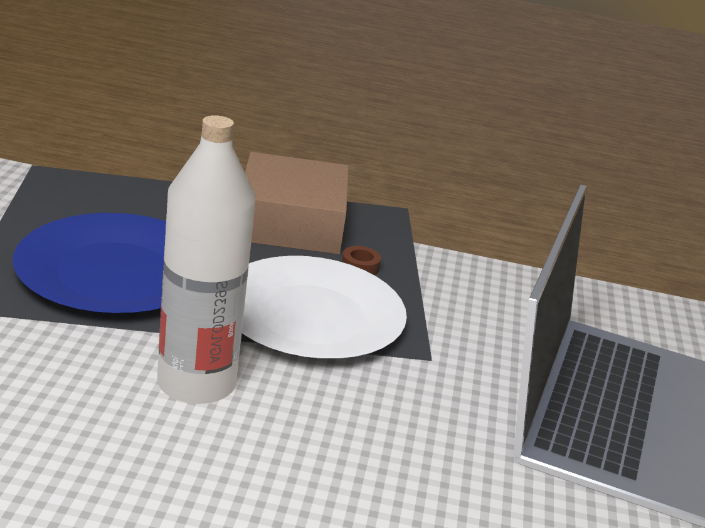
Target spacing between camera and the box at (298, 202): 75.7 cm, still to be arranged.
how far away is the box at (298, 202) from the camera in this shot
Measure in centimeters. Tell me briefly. Around 142.5 cm.
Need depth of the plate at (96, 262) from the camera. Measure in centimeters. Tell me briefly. 133.9 cm or so.
